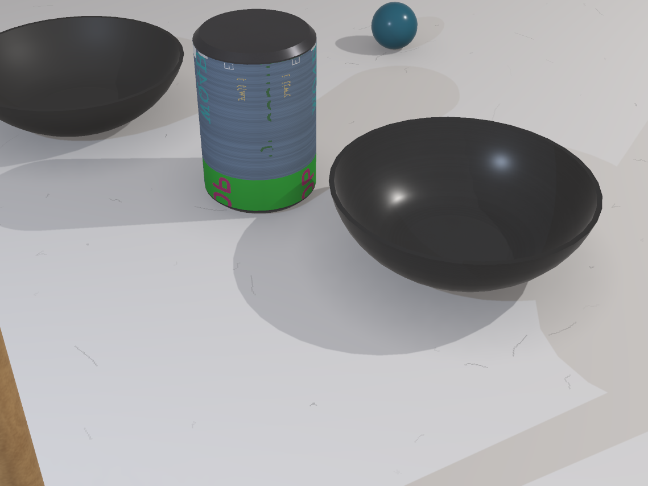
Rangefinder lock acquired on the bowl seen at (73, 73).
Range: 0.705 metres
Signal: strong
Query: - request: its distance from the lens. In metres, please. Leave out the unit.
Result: 0.705
